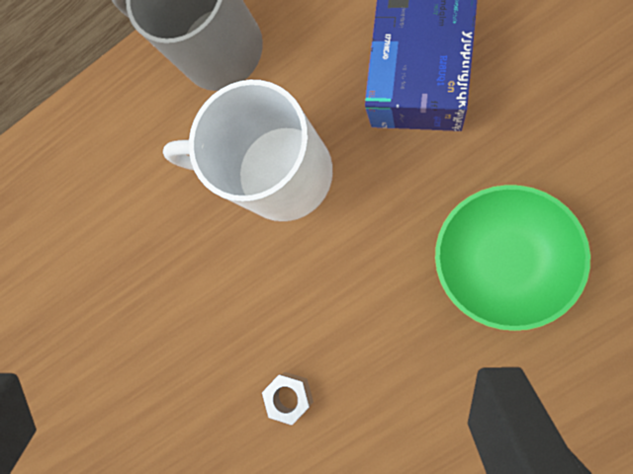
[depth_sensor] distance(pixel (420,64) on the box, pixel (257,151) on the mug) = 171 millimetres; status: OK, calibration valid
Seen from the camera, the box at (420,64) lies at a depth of 397 millimetres.
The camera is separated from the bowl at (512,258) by 413 millimetres.
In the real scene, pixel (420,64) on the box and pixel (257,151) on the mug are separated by 171 millimetres, point to point.
